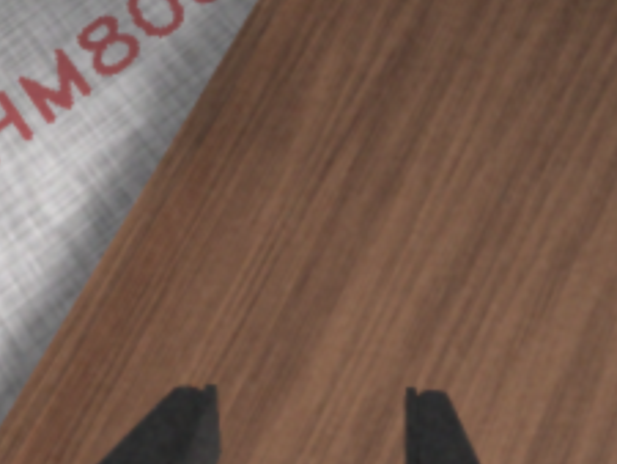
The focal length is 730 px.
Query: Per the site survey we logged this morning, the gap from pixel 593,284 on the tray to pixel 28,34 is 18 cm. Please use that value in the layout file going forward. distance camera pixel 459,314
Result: Roughly 17.5 cm.
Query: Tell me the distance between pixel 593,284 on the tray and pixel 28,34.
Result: 18 cm.
